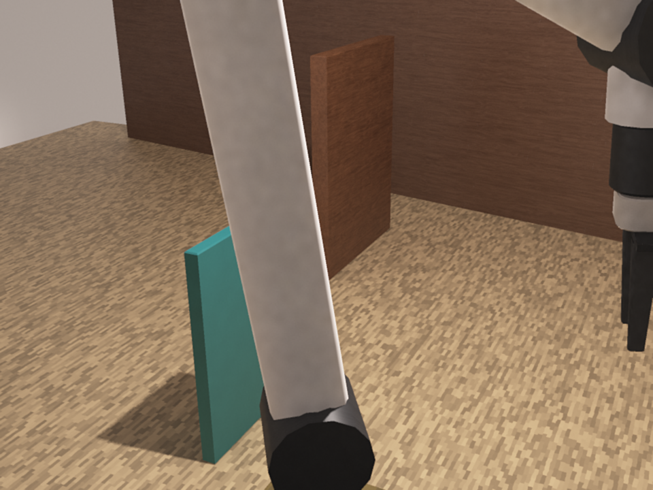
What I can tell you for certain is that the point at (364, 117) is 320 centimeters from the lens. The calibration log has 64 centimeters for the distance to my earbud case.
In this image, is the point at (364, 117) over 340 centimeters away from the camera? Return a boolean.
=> false
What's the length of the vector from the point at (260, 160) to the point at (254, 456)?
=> 174 centimeters
